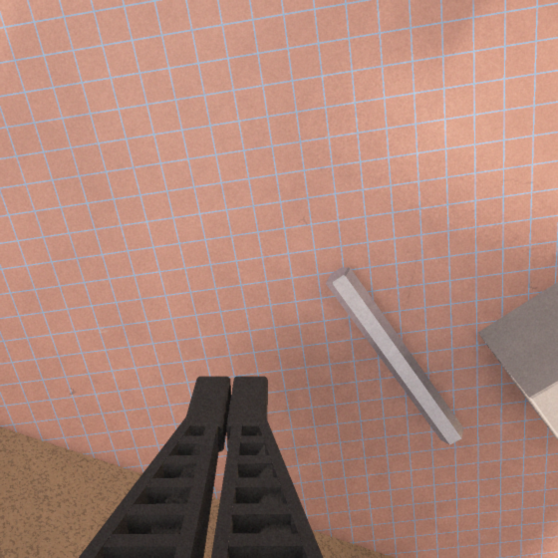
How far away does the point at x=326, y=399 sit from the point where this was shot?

roughly 0.172 meters

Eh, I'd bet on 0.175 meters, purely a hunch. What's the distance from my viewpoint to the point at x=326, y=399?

roughly 0.172 meters

